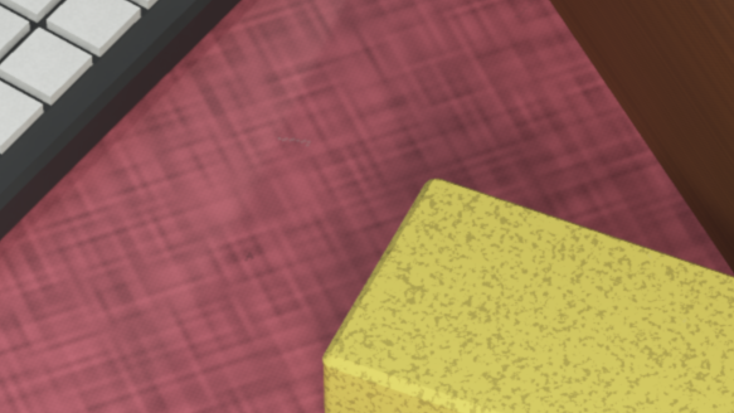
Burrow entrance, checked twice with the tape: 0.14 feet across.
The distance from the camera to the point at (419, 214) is 5 feet.
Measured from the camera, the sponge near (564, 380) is 4.9 feet away.
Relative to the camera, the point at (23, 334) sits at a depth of 5.1 feet.
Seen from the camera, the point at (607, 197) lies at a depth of 5.2 feet.
